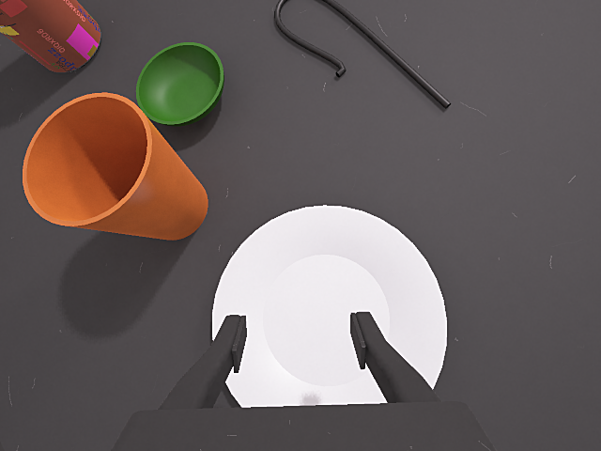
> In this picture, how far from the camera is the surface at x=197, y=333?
about 27.9 cm
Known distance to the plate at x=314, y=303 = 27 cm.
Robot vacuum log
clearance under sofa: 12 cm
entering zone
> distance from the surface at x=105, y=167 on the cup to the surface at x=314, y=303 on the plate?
about 19.7 cm
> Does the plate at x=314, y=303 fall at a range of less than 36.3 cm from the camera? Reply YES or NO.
YES
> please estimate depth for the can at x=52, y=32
about 33 cm
